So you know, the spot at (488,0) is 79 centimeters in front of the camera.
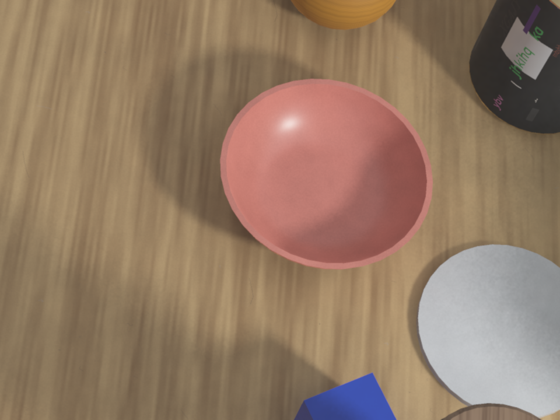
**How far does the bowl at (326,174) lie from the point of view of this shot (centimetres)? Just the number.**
71.7

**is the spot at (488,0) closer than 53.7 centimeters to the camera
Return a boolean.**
False

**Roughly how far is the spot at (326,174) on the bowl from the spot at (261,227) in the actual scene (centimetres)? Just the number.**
5.1

